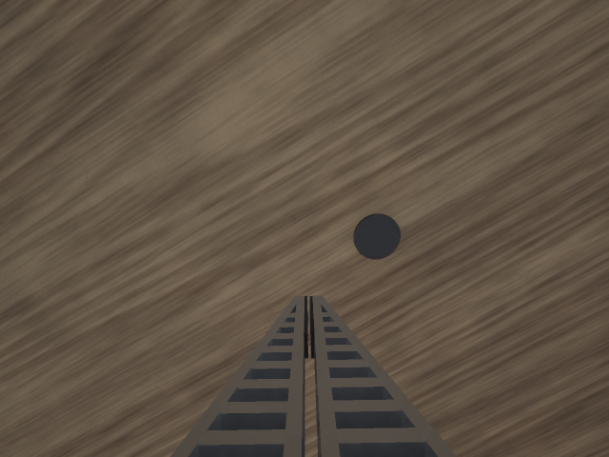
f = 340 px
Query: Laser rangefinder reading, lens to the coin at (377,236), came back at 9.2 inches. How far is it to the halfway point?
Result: 4.6 inches
